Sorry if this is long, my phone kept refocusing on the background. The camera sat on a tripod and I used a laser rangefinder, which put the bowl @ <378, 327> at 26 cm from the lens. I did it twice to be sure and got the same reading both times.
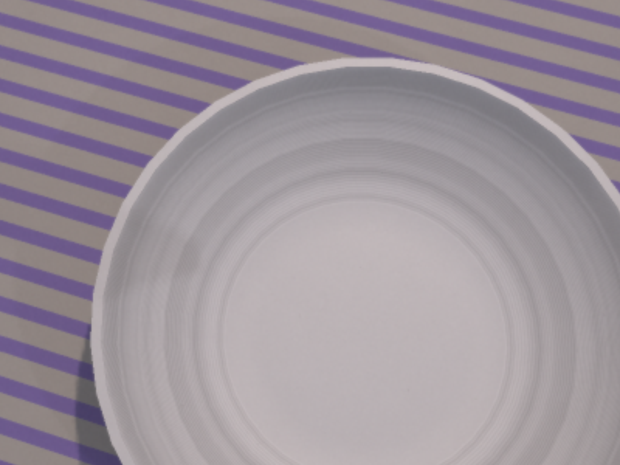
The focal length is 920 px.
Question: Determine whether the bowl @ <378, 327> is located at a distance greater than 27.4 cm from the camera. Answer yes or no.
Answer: no

